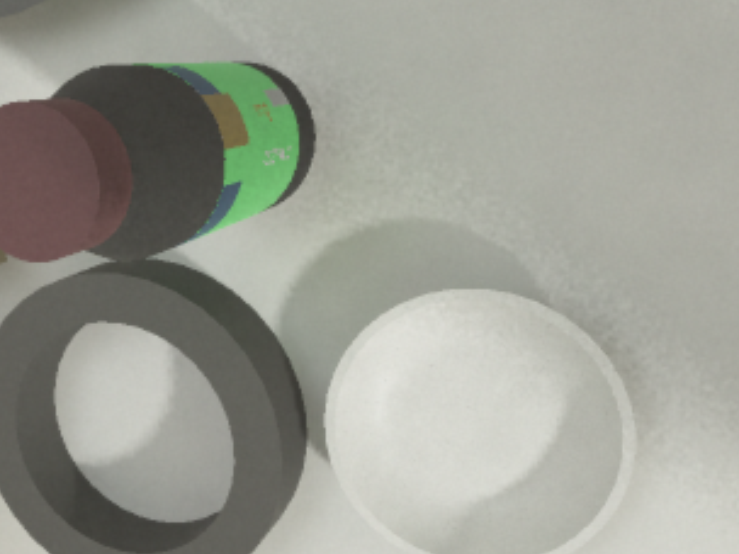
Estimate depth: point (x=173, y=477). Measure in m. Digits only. 0.315
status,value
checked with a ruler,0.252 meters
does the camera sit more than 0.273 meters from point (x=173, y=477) No.
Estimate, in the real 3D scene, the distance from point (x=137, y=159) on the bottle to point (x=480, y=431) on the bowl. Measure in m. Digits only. 0.109
